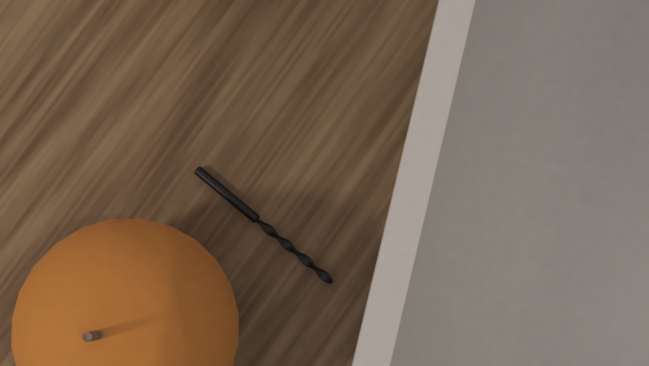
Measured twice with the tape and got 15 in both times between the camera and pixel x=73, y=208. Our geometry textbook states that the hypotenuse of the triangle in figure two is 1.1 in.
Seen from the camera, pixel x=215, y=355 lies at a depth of 12.6 in.
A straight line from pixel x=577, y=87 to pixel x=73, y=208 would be 8.2 in long.
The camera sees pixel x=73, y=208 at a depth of 15 in.
